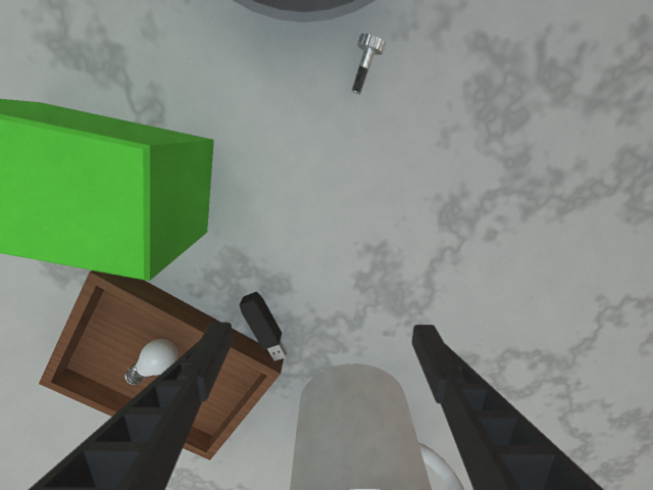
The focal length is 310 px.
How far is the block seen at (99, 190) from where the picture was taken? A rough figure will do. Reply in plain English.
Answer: The range from the camera to the block seen at (99, 190) is 0.1m.
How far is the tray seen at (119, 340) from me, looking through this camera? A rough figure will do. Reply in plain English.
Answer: The range from the camera to the tray seen at (119, 340) is 0.2m.
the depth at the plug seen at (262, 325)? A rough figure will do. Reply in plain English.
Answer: The z-distance from the camera to the plug seen at (262, 325) is 0.18m.
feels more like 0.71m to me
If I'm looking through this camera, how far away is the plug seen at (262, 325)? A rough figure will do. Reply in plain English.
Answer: The plug seen at (262, 325) sits 0.18m from the camera.
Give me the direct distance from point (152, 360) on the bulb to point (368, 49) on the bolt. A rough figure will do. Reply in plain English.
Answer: A string stretched from point (152, 360) on the bulb to point (368, 49) on the bolt would measure 0.2m.
